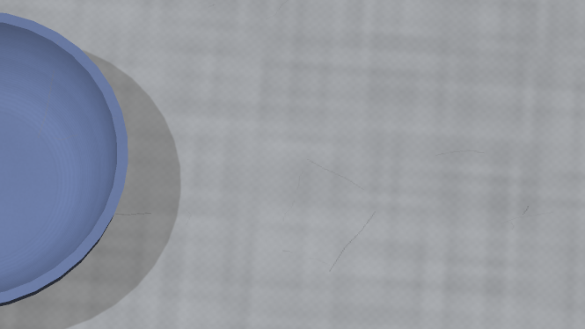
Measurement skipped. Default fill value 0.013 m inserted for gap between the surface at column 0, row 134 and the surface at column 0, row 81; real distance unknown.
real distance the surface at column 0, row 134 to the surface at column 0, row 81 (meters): 0.015
